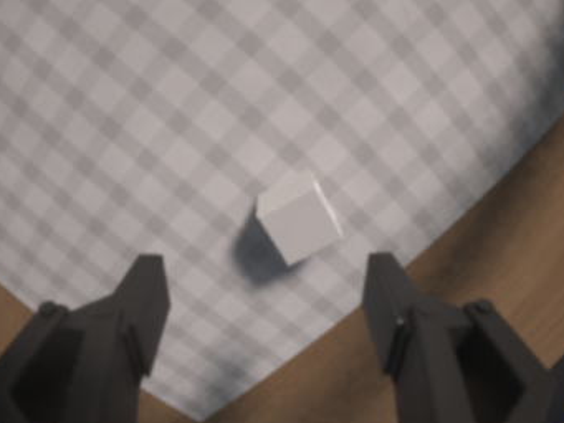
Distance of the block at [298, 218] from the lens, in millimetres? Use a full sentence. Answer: Relative to the camera, the block at [298, 218] sits at a depth of 159 mm.
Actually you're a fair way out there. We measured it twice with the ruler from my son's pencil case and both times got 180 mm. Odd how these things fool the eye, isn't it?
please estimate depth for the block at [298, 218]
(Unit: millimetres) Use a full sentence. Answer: The block at [298, 218] is at a depth of 180 mm.
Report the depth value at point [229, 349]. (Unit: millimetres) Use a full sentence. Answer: The range from the camera to point [229, 349] is 246 mm.
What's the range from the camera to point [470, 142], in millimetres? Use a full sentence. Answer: The camera depth at point [470, 142] is 200 mm.
